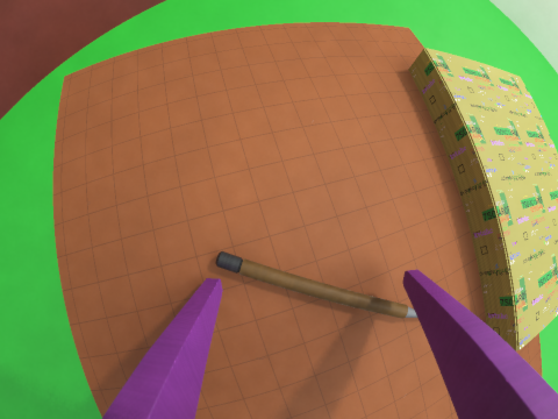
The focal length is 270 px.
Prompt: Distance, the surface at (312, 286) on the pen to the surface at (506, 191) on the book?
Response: roughly 127 mm

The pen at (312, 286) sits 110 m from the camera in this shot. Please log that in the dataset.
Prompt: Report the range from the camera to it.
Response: I think there's been a mix-up: it looks like 112 mm, not 110 m.

